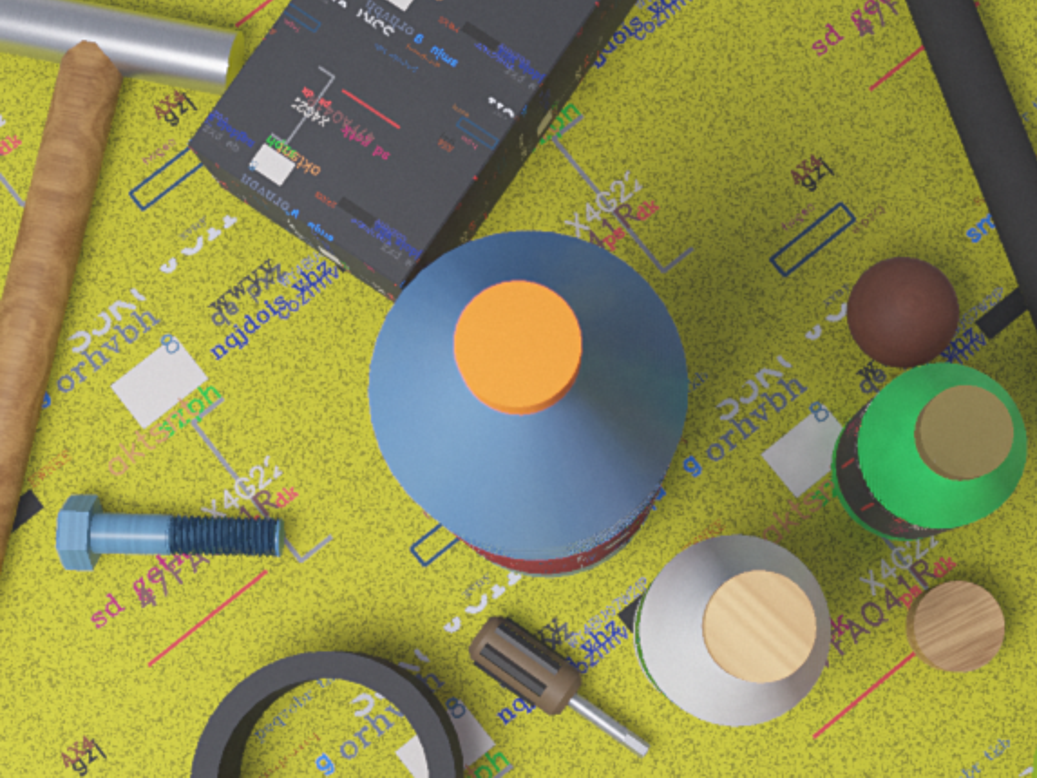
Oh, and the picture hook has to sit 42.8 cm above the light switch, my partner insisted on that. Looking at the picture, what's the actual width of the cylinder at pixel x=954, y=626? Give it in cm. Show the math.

Depth ≈ 74.7 cm
Opposite edges: (905, 626), (1003, 626)
Size in the image = 1003 - 905 = 98 px
Focal length ≈ 1990 px
Actual size = depth × size in the image / focal length = 74.7 × 98 / 1990 = 3.7 cm
